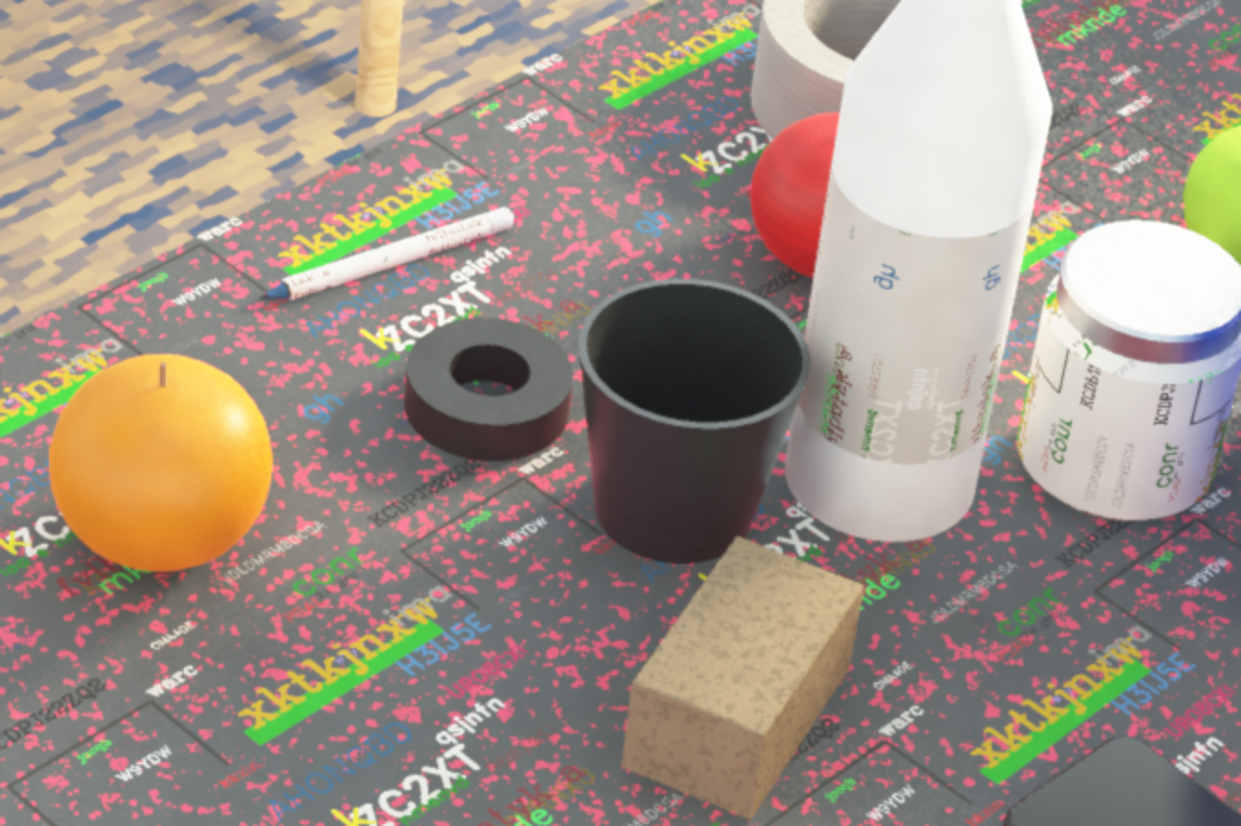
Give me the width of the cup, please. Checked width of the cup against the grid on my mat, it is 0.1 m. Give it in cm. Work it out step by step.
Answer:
True span: about 10.0 cm (from the question)
Answer: 10.0 cm
